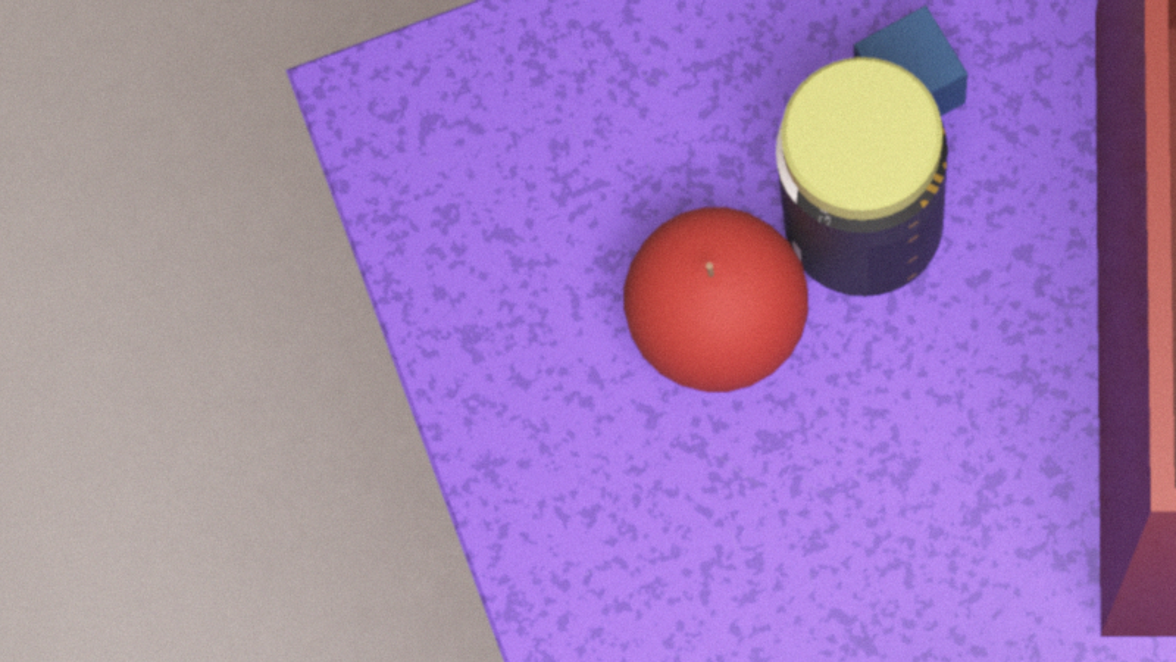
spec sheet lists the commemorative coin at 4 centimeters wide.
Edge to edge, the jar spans 6 centimeters.
